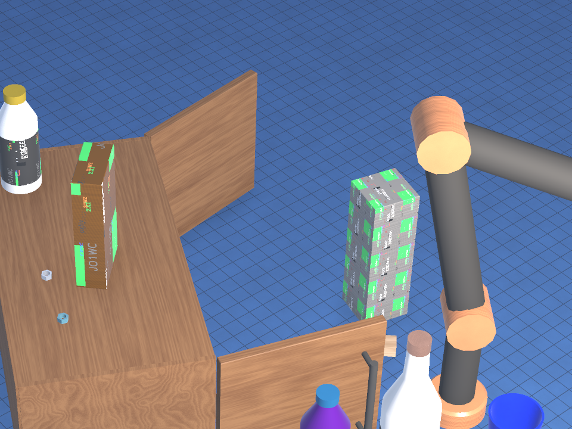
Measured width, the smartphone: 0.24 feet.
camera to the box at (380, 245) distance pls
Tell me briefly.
8 feet or so.
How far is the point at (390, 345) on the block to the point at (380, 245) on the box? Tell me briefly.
Roughly 0.5 feet in a straight line.
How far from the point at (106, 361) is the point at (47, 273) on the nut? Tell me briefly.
~0.6 feet
